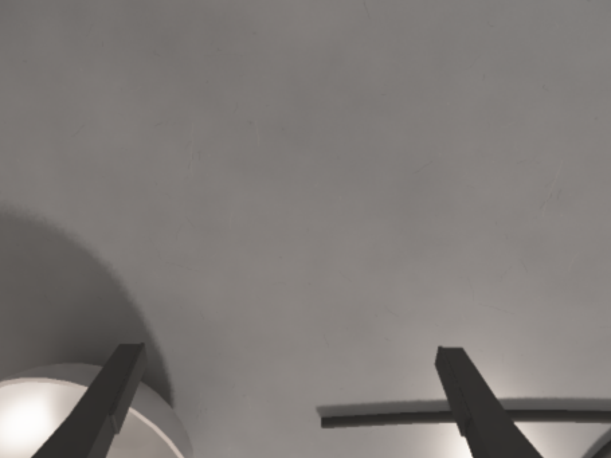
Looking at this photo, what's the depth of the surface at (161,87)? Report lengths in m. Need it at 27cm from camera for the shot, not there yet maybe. Approximately 0.215 meters.
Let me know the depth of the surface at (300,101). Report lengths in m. Its depth is about 0.209 meters.
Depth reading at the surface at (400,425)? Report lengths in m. That's 0.277 meters.
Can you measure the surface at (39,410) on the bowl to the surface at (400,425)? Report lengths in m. ~0.234 meters
